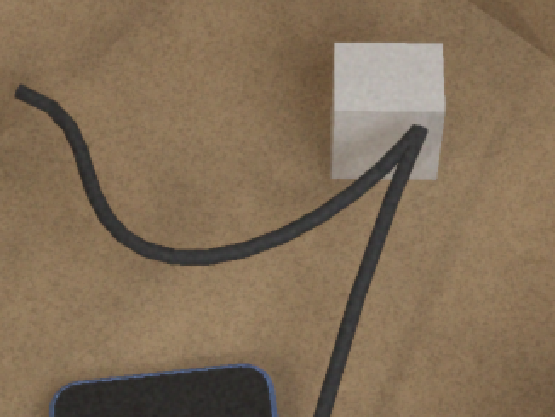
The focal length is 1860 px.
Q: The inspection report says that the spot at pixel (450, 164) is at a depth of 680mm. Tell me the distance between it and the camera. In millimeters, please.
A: Based on your figure, 680mm.
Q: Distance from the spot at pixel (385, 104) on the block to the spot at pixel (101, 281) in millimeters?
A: Straight line: 117mm.
